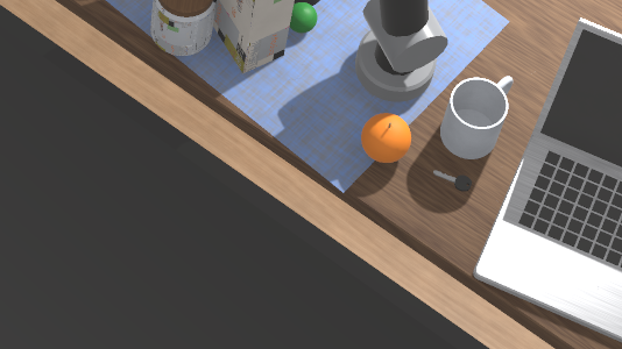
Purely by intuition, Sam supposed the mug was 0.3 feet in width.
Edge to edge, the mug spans 0.2 feet.
